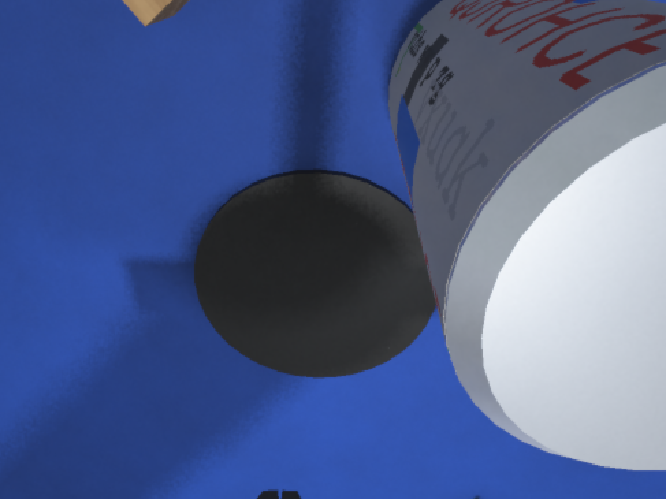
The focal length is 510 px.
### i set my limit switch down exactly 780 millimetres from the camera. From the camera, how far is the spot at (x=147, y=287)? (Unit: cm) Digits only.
21.3

